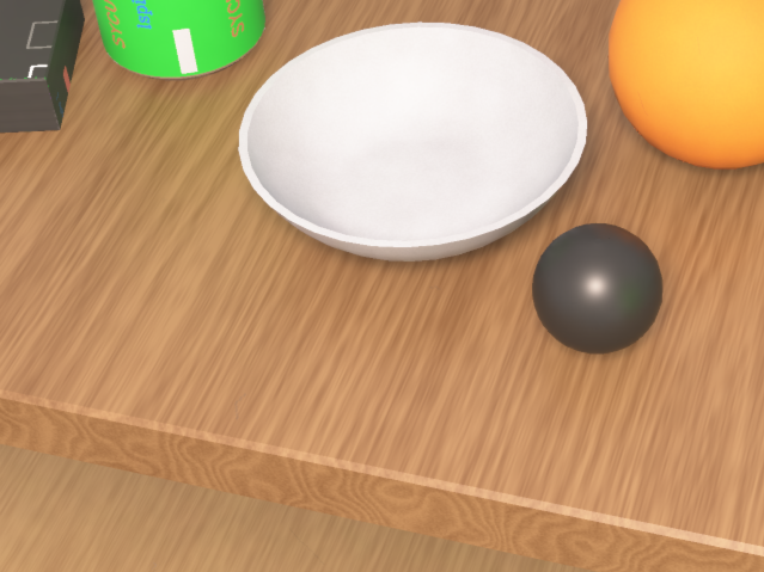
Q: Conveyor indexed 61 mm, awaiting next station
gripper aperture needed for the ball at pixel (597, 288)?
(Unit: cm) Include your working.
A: Depth ≈ 55.2 cm
Edge pixels: (532, 288), (661, 288)
Apparent size = 661 − 532 = 129 px
Focal length ≈ 1720 px
Real size = depth × apparent size ÷ focal length = 55.2 × 129 ÷ 1720 = 4.1 cm
